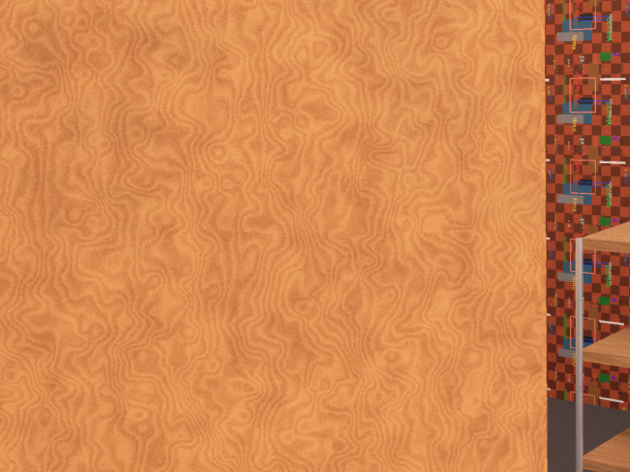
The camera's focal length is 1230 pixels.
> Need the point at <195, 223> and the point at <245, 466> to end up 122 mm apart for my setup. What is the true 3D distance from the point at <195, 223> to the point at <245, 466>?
99 mm
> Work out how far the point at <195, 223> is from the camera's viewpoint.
460 mm
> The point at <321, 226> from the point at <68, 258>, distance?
97 mm
